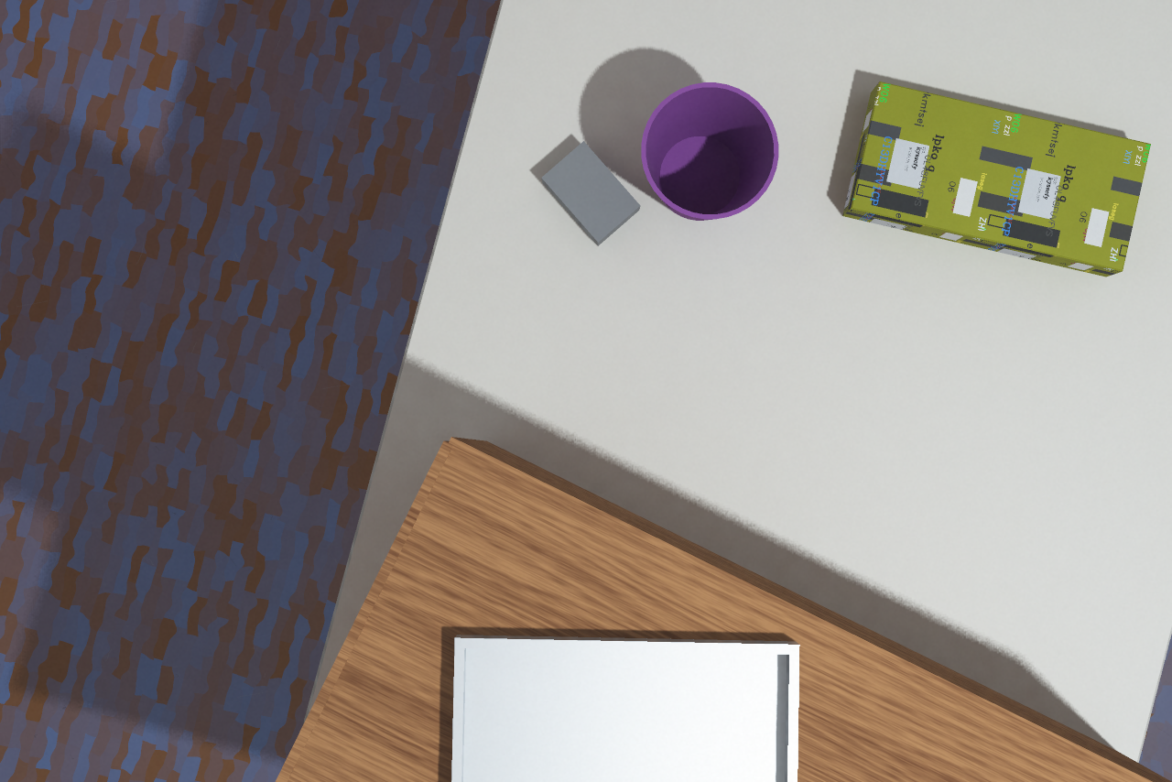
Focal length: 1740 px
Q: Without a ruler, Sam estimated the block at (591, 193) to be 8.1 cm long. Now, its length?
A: About 5.9 cm
